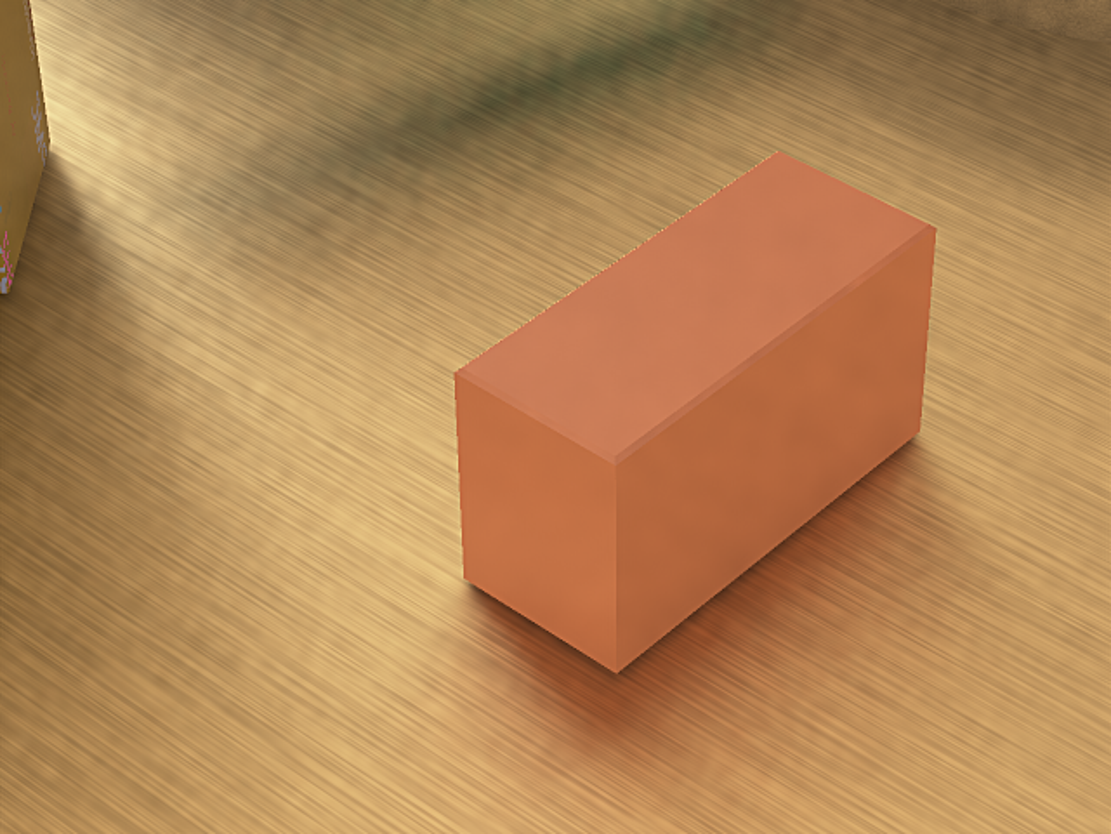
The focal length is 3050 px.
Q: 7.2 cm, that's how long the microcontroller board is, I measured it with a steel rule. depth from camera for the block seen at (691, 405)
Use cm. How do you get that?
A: Real span: about 10.9 cm
Edges: (465, 579), (916, 219)
Span in pixels = sqrt((916 - 465)^2 + (579 - 219)^2) = 577 px
Distance = focal length * real span / span in pixels = 3050 * 10.9 / 577 = 57.6 cm
